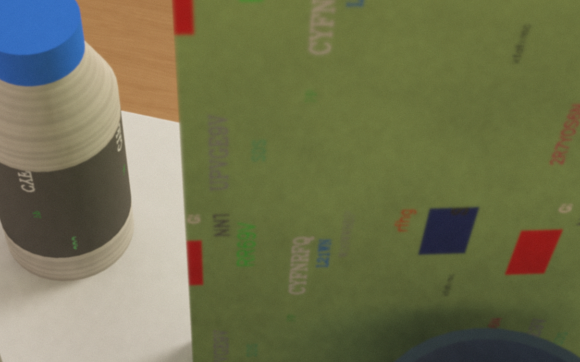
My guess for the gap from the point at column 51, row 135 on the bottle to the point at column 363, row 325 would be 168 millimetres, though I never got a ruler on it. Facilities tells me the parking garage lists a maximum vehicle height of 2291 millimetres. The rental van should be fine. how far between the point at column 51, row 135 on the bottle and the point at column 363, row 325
114 millimetres.
